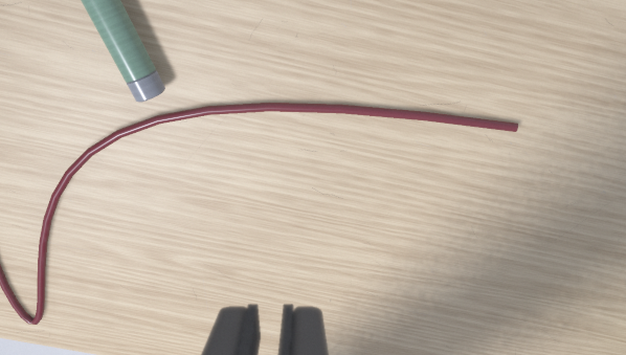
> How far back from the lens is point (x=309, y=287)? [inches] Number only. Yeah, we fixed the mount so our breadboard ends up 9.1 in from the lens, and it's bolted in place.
15.1
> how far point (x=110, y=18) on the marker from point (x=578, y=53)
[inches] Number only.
10.3
